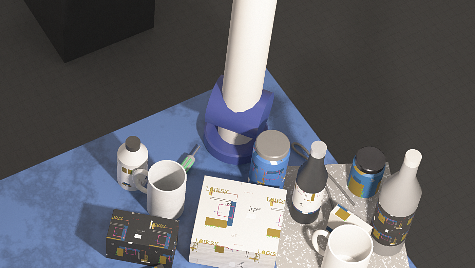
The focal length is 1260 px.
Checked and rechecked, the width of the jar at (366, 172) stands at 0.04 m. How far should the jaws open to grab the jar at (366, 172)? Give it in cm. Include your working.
Real size = 4.0 cm (given)
Answer: 4.0 cm
